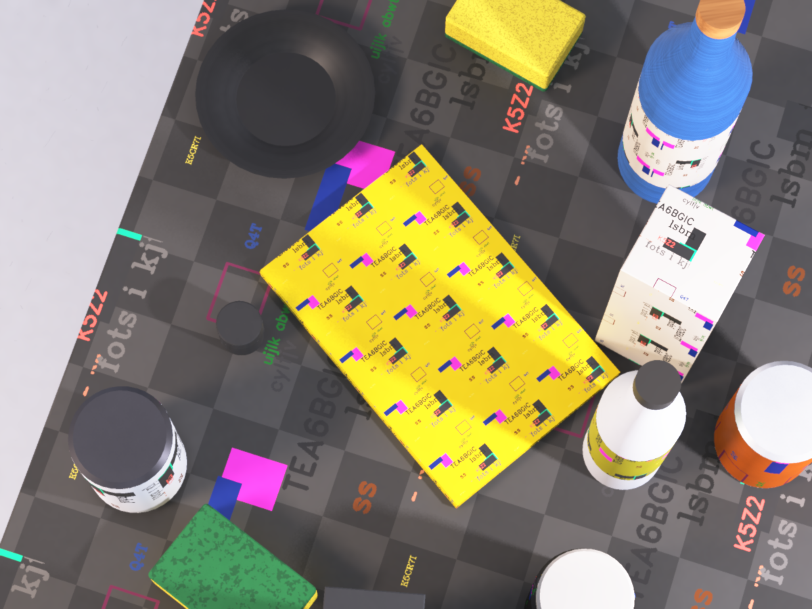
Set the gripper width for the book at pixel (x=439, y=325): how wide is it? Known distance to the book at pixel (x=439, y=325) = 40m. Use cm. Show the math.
40m can't be right, so I'll go by the picture.
Depth ≈ 162.3 cm
Edge pixels: (358, 390), (518, 256)
Size in pixels = sqrt((518 - 358)^2 + (390 - 256)^2) = 209 px
Focal length ≈ 2130 px
True size = depth * size in pixels / focal length = 162.3 * 209 / 2130 = 15.9 cm
